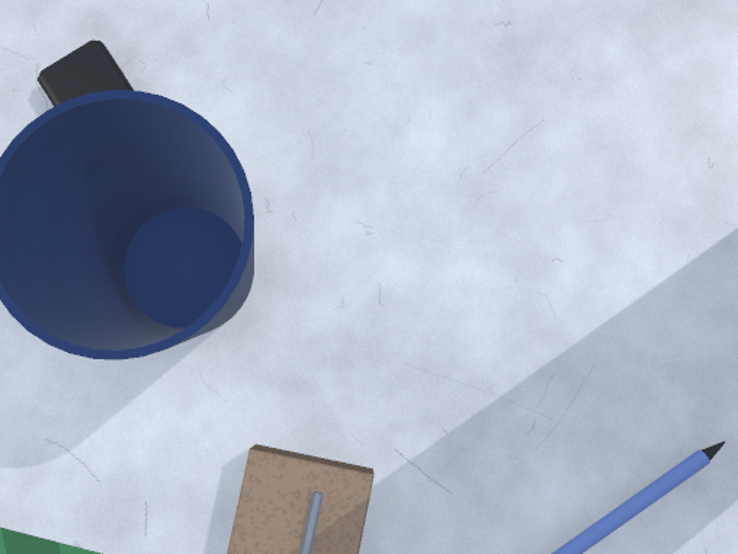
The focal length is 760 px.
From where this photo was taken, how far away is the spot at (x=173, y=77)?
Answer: The camera is separated from the spot at (x=173, y=77) by 35 cm.
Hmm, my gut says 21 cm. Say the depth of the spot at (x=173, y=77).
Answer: The distance from the camera to the spot at (x=173, y=77) is 35 cm.
